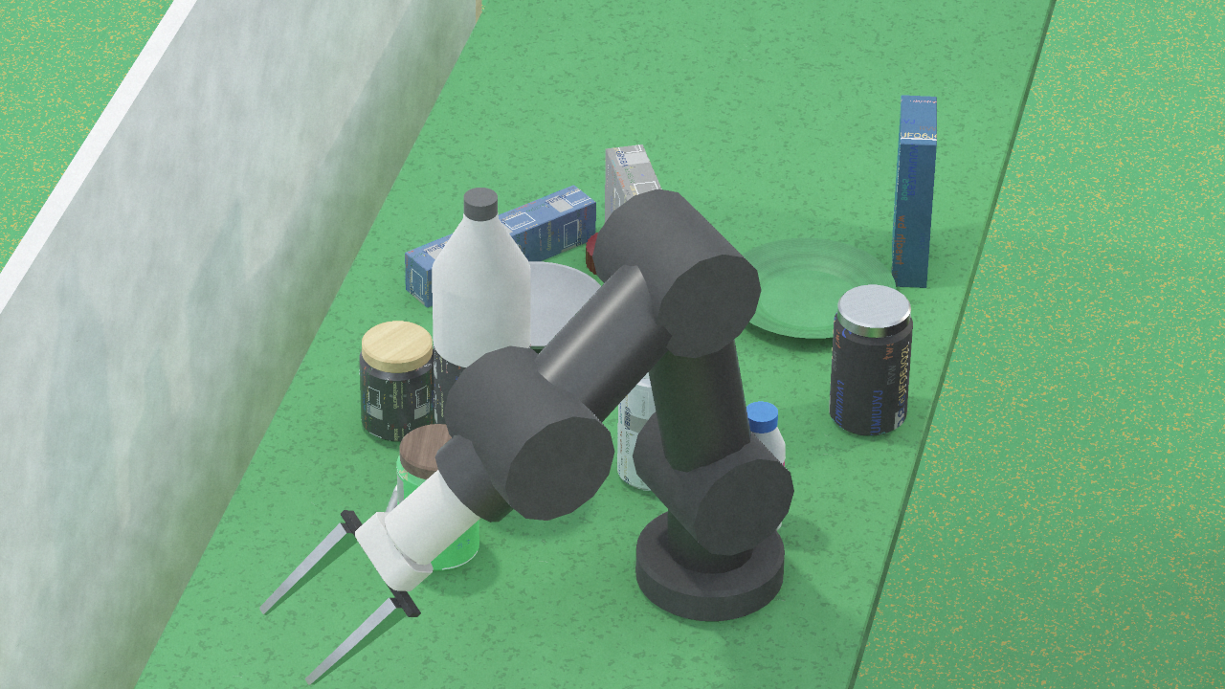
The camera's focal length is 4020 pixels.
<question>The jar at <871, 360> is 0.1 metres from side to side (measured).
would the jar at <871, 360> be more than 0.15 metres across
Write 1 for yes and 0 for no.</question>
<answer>0</answer>
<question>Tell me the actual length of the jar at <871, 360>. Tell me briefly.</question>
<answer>0.2 metres.</answer>
